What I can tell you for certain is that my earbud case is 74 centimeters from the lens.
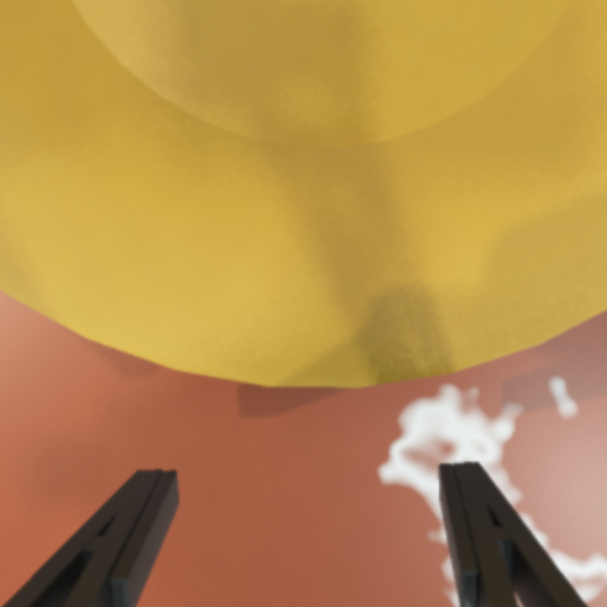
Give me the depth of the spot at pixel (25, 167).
Approx. 13.4 centimeters.

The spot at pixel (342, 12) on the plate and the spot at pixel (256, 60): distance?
Approx. 1.7 centimeters.

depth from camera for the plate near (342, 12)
Approx. 13.3 centimeters.

